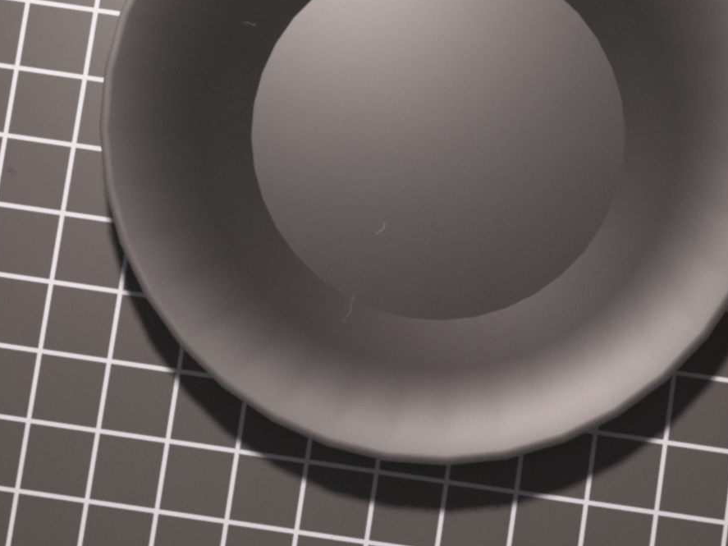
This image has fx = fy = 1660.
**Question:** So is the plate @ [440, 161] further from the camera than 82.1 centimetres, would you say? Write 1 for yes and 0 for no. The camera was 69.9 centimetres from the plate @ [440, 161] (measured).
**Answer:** 0.

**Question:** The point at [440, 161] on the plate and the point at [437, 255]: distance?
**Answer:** 4 centimetres.

